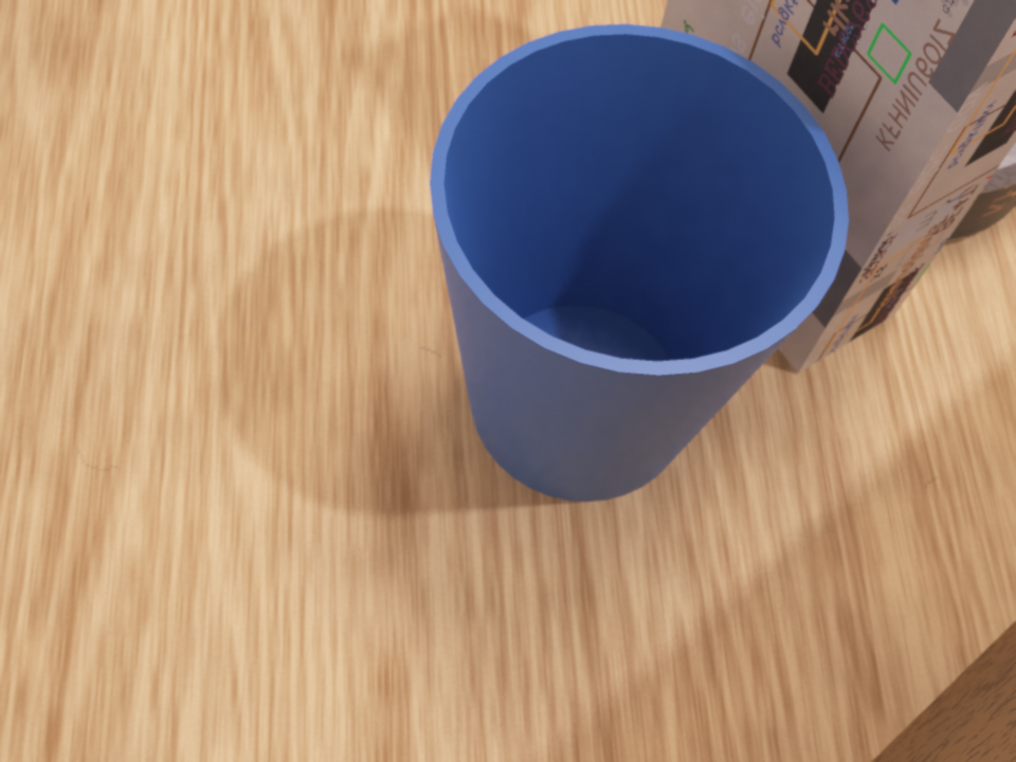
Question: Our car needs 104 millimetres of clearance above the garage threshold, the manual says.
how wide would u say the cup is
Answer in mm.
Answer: 103

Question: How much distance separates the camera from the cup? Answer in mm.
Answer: 351

